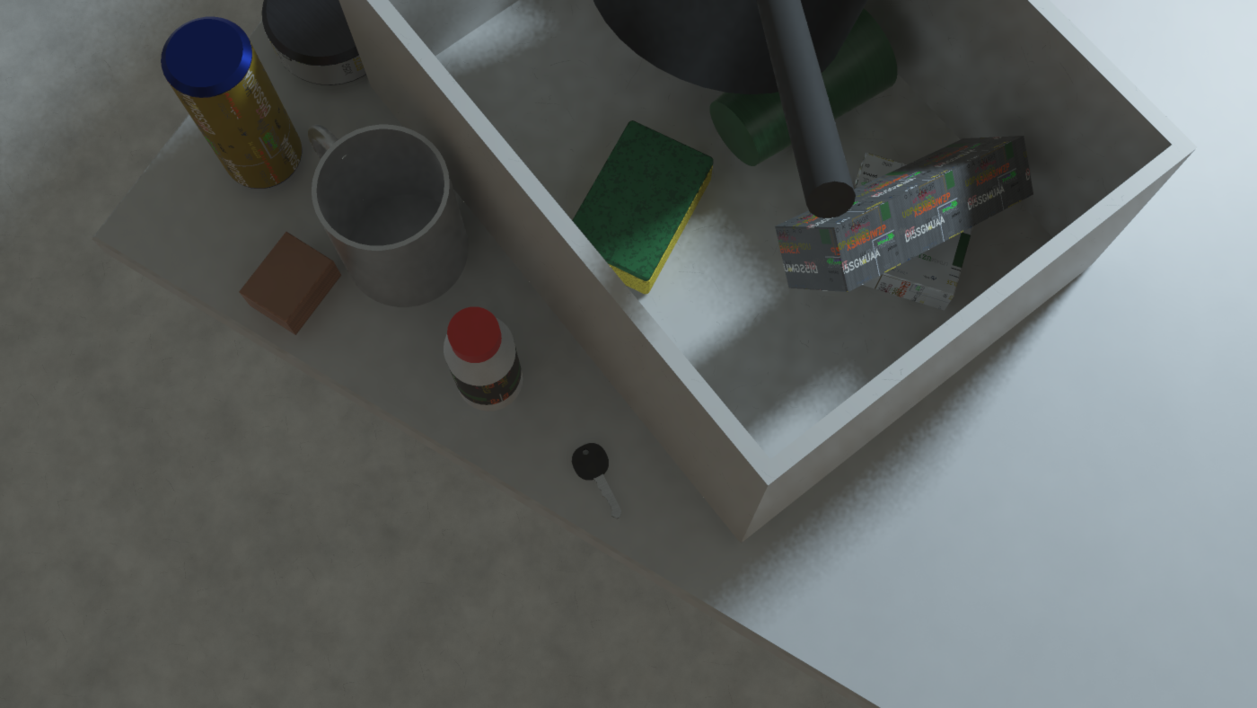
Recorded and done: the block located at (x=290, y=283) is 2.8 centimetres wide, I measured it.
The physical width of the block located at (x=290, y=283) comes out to 2.8 centimetres.
